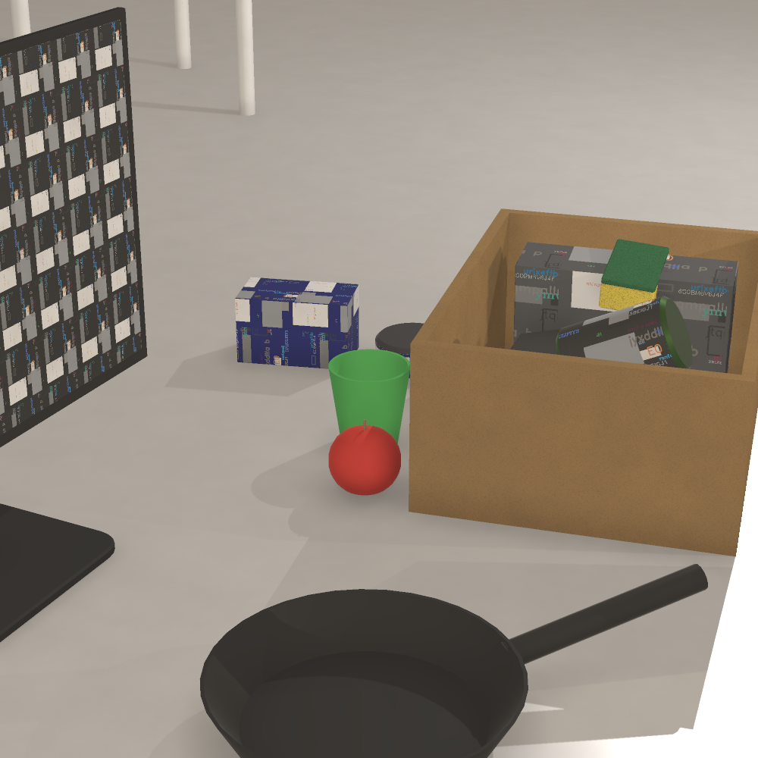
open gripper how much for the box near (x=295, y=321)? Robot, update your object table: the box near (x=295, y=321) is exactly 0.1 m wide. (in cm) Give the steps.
True span = 10.0 cm (your figure)
There's nothing to calculate: the width is 10.0 cm.
